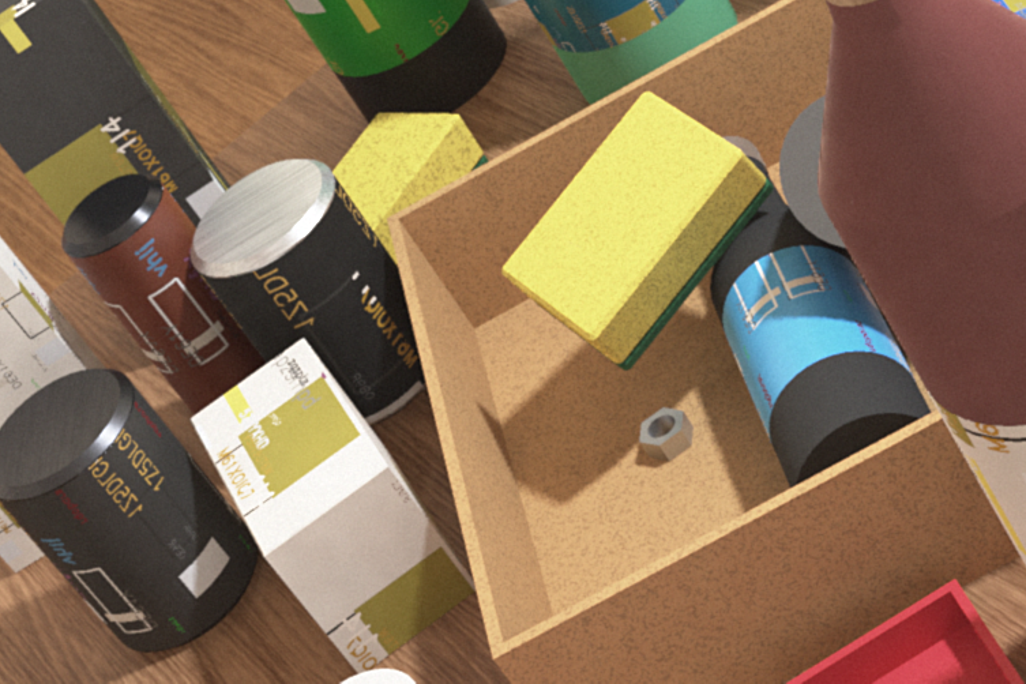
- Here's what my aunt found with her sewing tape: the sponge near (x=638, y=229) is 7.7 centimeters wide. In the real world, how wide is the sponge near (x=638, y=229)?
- 7.7 centimeters.
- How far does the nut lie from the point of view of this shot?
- 121.1 centimeters.
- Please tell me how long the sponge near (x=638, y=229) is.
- 11 centimeters.
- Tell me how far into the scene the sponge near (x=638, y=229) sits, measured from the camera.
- 118.8 centimeters.
